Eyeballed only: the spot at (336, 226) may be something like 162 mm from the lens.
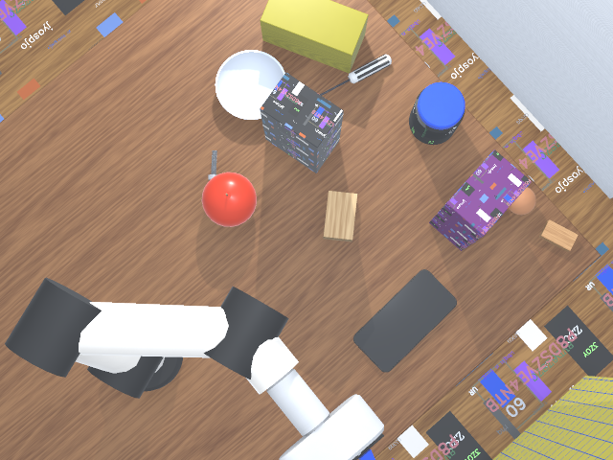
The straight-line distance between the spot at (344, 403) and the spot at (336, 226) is 318 mm.
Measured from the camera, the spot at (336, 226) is 1337 mm away.
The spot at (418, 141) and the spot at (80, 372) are 606 mm apart.
